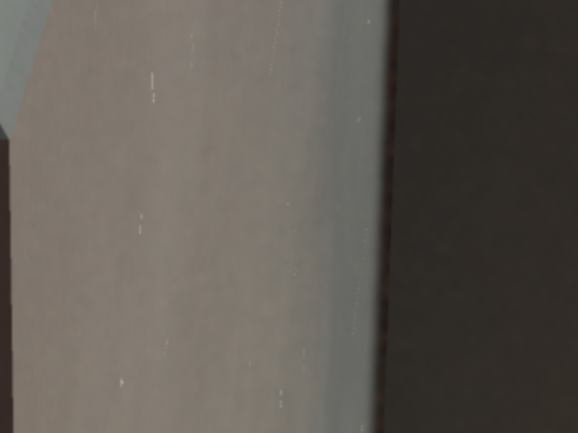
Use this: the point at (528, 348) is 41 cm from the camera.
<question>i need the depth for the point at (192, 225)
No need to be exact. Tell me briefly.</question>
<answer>The depth at the point at (192, 225) is 26 cm.</answer>
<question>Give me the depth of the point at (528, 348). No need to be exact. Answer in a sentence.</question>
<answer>In camera coordinates, the point at (528, 348) has a depth of 41 cm.</answer>
